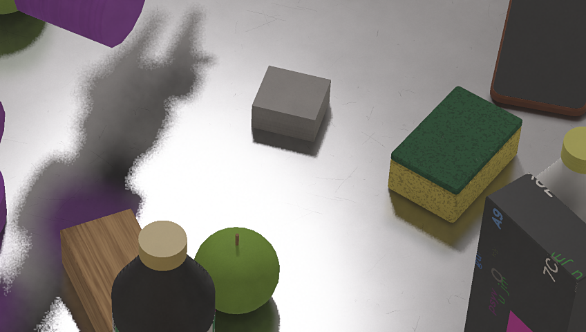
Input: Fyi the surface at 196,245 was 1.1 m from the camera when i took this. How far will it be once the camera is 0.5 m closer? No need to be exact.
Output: 0.6 m
